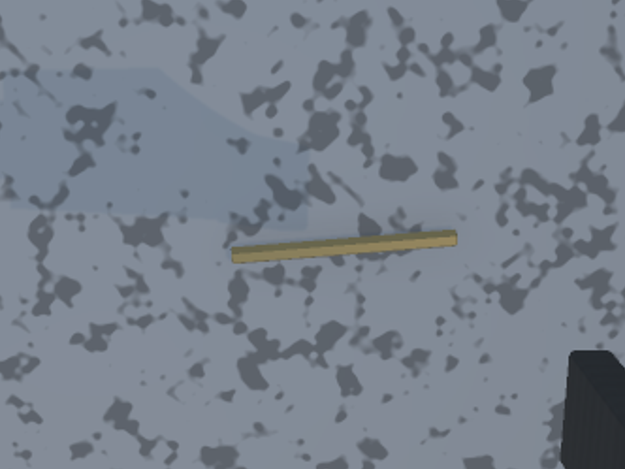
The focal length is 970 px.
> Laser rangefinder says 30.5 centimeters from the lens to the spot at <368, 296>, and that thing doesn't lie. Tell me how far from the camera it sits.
30.5 centimeters.
